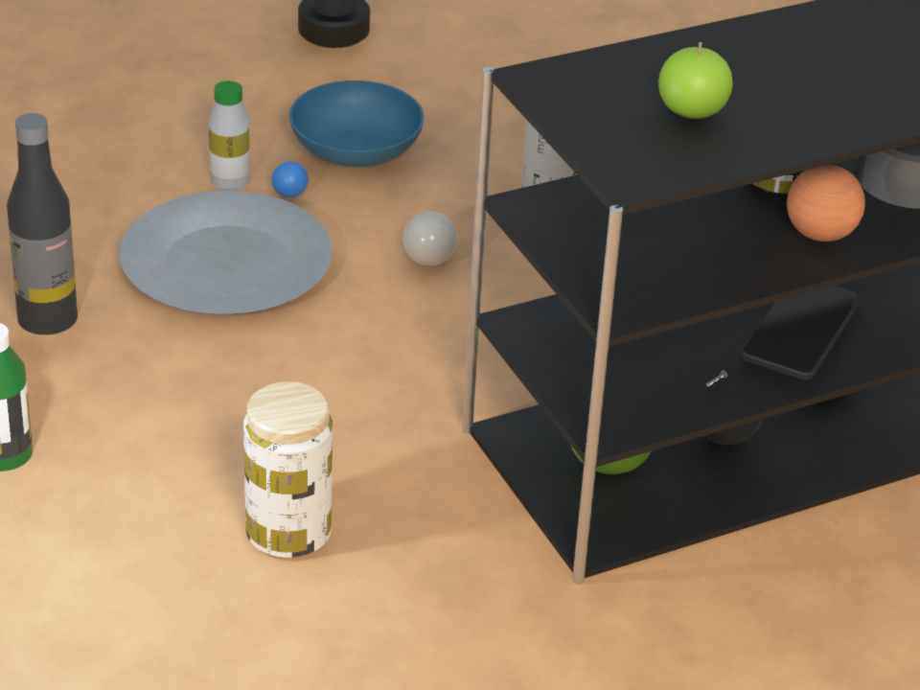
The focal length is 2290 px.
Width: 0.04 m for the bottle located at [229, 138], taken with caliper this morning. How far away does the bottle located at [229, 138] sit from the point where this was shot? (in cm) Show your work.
True span ≈ 4.0 cm, as given
Edge pixels: (209, 136), (248, 135)
Span in the image = sqrt((248 - 209)^2 + (136 - 135)^2) = 39 px
Depth = focal length * true span / span in the image = 2290 * 4.0 / 39 = 234.9 cm
